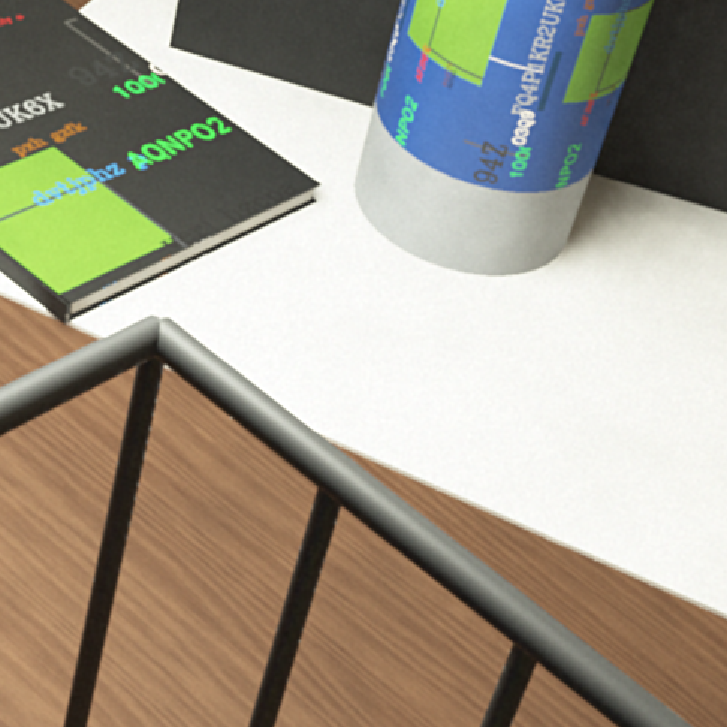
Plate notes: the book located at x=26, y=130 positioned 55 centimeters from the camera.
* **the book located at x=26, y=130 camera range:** 55 centimeters.
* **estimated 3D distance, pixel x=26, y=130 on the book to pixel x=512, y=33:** 14.2 centimeters.
